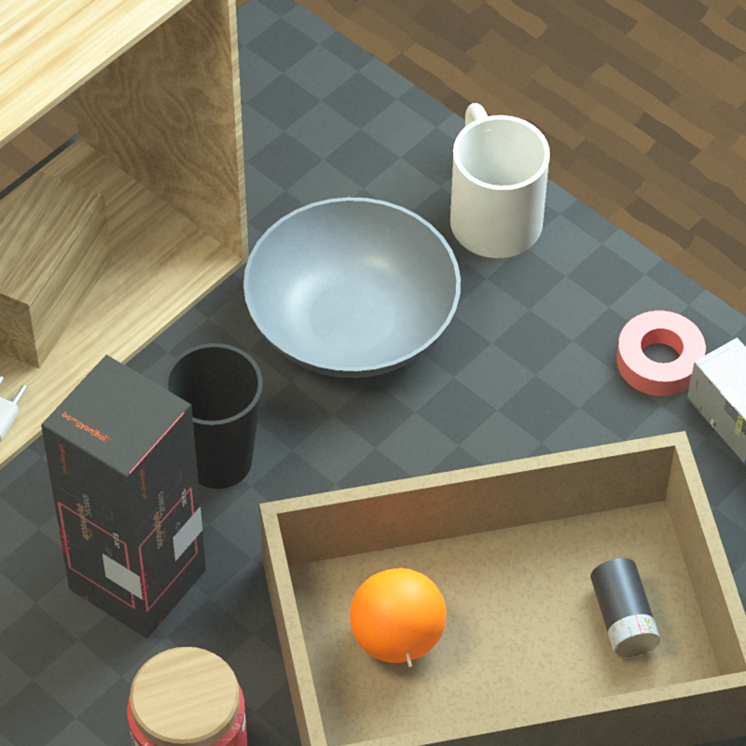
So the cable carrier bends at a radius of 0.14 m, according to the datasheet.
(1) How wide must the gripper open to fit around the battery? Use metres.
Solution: 0.03 m
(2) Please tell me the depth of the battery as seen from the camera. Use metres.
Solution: 1.81 m
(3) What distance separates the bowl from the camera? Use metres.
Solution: 2 m
